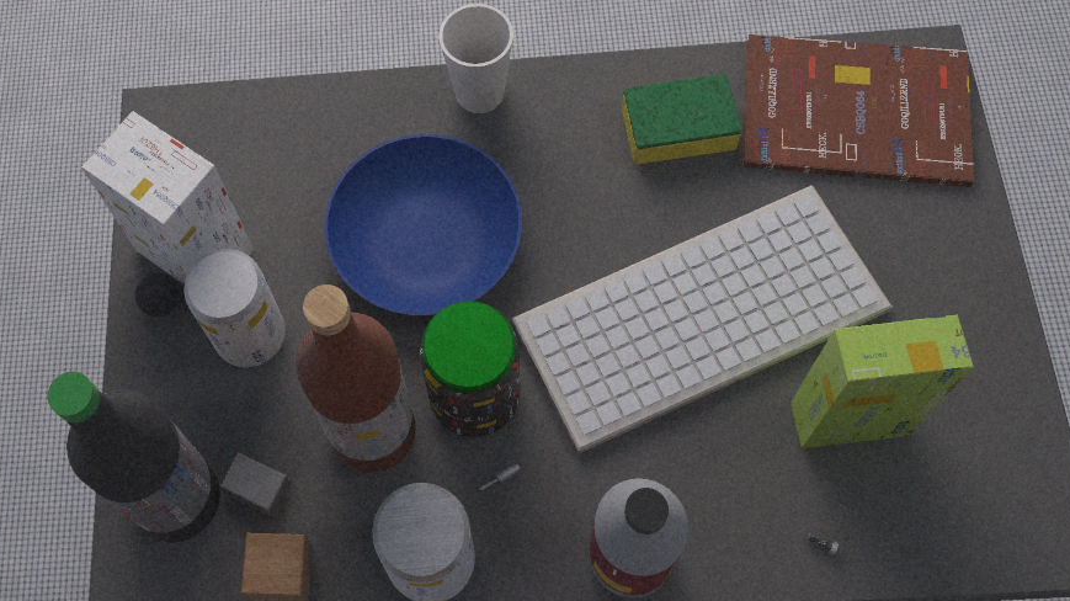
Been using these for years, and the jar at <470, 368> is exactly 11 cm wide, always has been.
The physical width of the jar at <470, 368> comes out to 11 cm.
